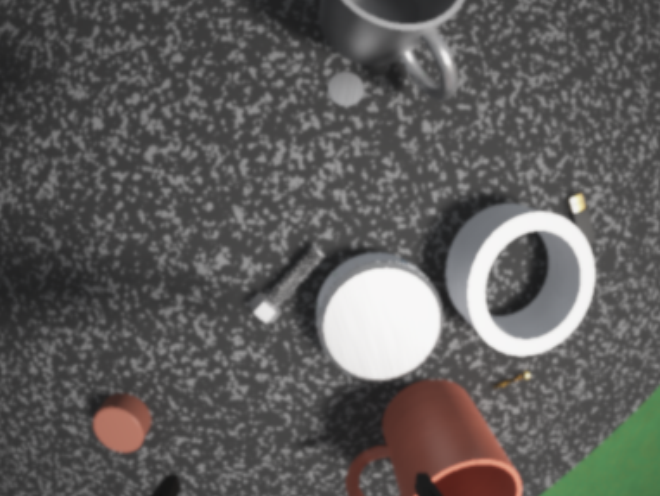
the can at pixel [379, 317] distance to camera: 11.5 inches
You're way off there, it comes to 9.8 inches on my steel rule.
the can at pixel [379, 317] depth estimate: 9.8 inches
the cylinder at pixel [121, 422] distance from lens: 10.3 inches
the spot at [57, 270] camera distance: 10.3 inches
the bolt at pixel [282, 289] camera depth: 10.3 inches
